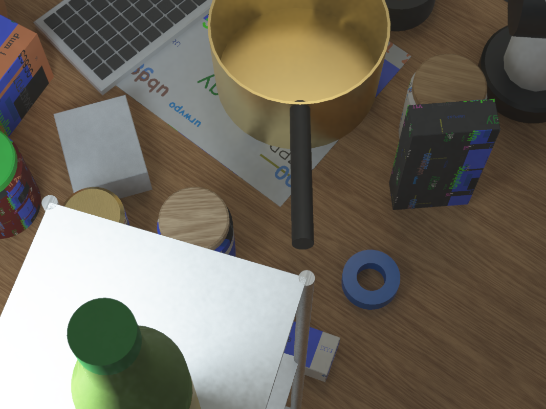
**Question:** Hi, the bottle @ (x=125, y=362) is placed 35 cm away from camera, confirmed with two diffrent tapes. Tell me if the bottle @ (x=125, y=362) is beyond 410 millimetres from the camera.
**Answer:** No.

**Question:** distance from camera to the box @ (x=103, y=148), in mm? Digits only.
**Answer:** 907

